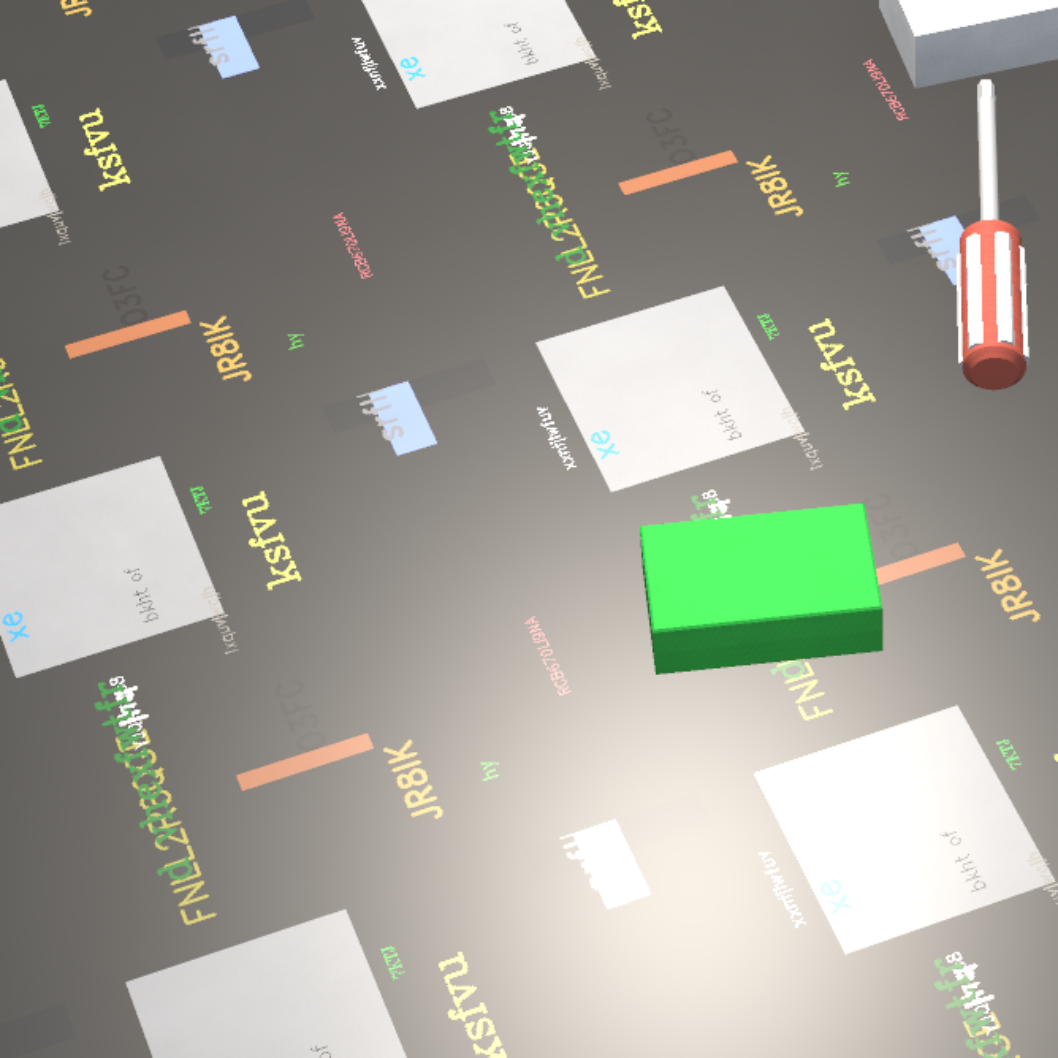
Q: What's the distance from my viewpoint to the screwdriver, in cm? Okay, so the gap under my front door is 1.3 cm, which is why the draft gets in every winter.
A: about 151 centimeters
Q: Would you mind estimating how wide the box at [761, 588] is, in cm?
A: about 5 centimeters
